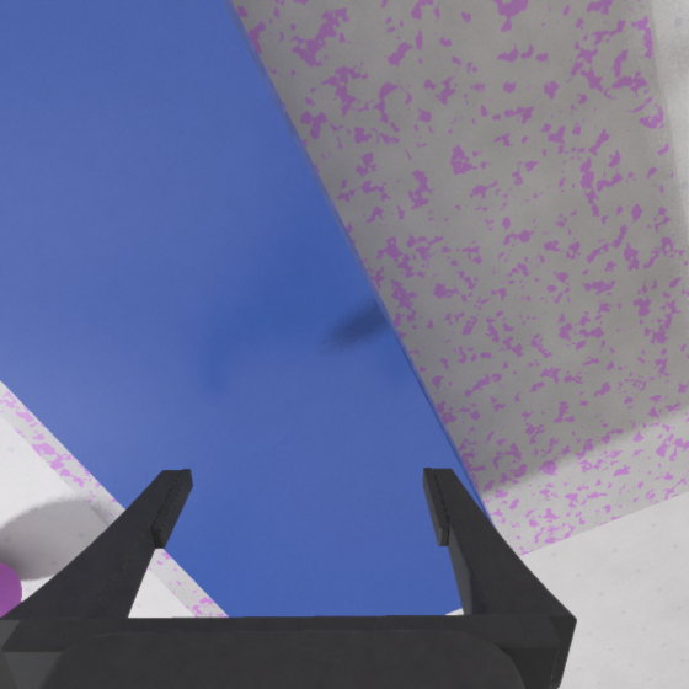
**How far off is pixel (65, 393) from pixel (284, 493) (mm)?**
~82 millimeters

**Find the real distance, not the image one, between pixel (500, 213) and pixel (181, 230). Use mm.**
~128 millimeters

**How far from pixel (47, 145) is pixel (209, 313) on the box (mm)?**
~59 millimeters

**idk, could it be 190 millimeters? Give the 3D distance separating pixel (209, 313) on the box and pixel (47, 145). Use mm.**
~59 millimeters

